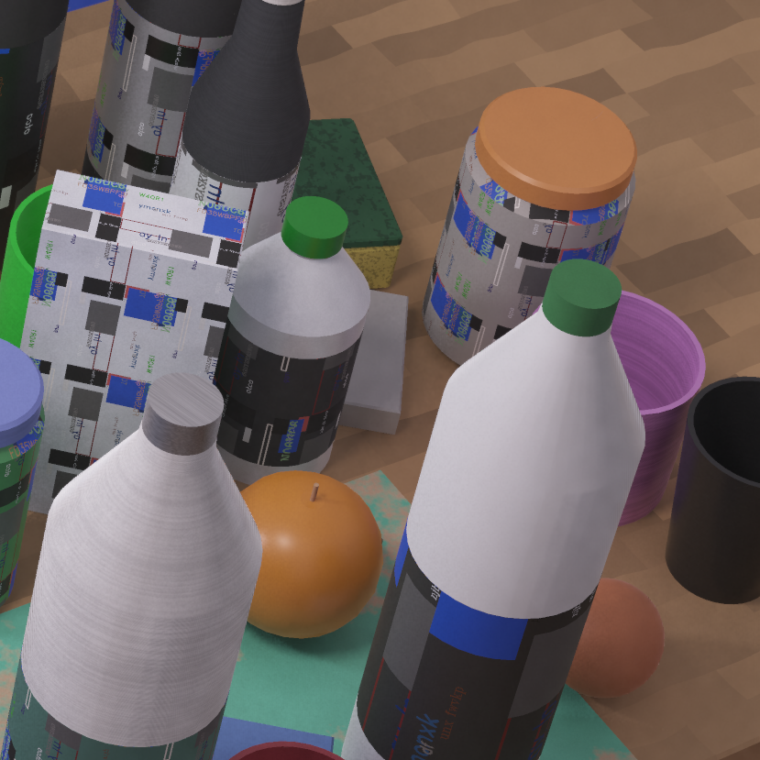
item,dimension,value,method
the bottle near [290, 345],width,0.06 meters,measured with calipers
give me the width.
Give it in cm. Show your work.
Real size: about 6.0 cm, as given
No estimate is needed, so the answer is 6.0 cm.
